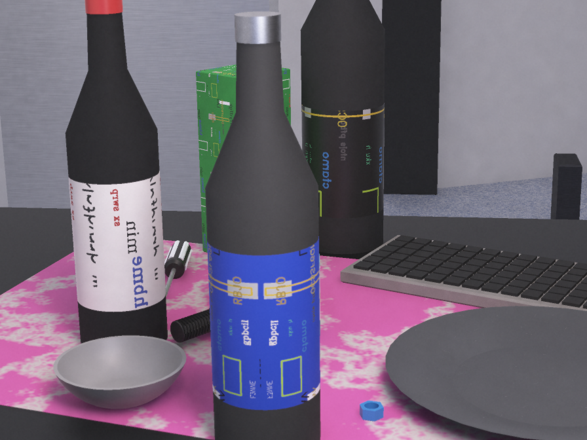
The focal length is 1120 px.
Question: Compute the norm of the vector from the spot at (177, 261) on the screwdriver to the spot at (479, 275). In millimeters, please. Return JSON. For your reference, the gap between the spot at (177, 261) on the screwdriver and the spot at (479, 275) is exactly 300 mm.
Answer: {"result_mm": 300}

